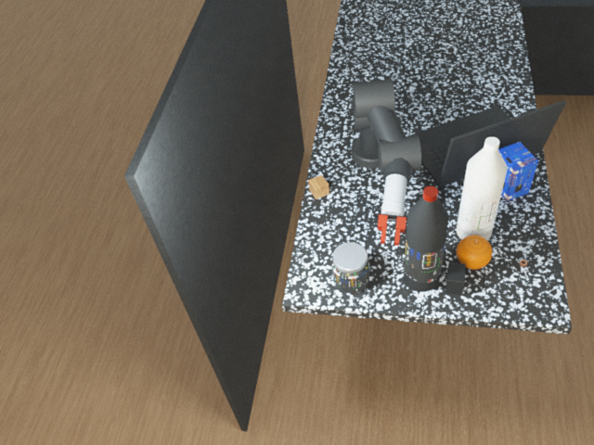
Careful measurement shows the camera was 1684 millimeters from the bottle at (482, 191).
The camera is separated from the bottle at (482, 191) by 1684 millimeters.
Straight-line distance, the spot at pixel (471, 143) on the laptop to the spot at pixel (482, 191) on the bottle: 245 millimeters.
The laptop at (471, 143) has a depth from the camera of 1866 millimeters.
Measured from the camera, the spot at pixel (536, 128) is 1943 millimeters away.
